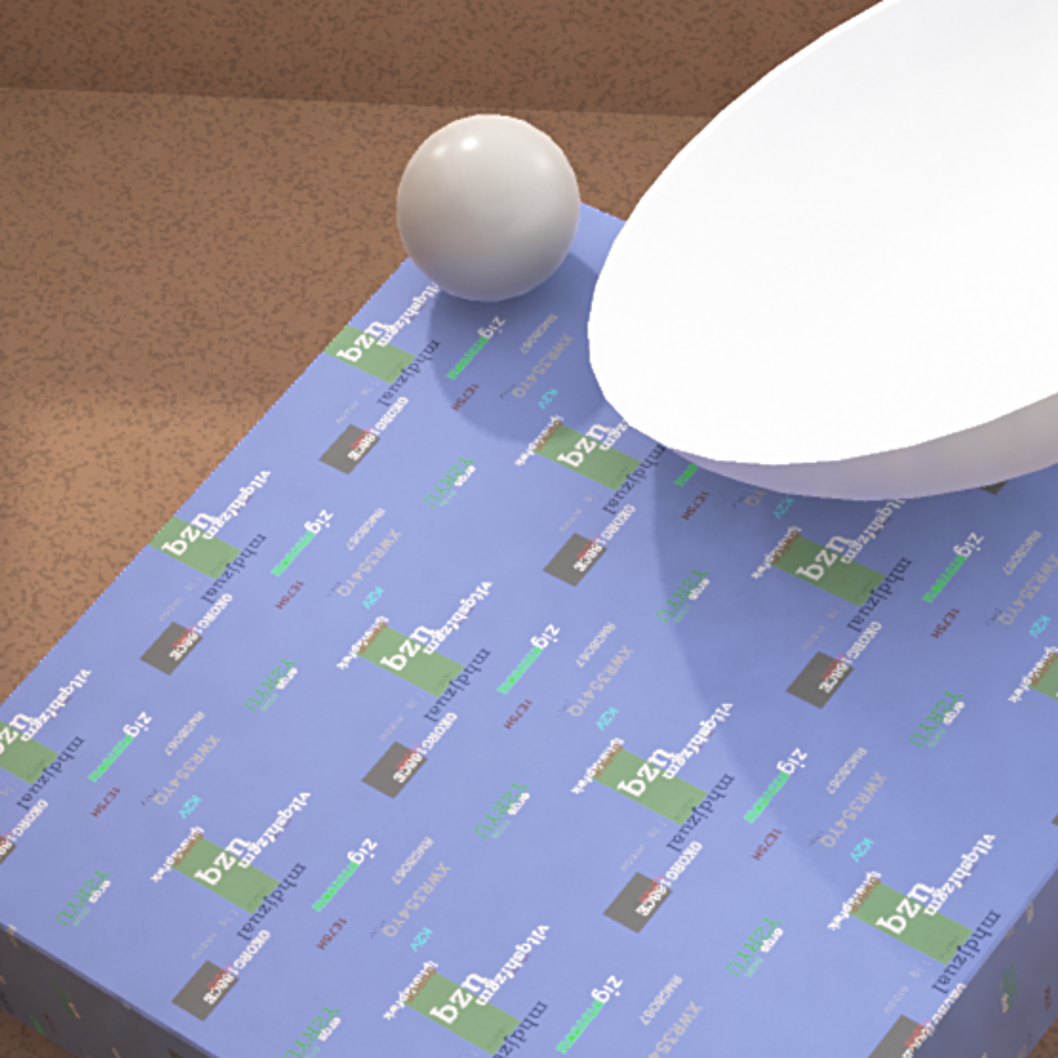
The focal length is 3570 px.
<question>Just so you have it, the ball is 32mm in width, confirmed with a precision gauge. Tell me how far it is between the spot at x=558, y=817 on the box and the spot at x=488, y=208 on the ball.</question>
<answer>around 114mm</answer>
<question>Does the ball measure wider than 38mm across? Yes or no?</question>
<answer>no</answer>
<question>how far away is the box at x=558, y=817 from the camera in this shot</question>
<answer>around 582mm</answer>
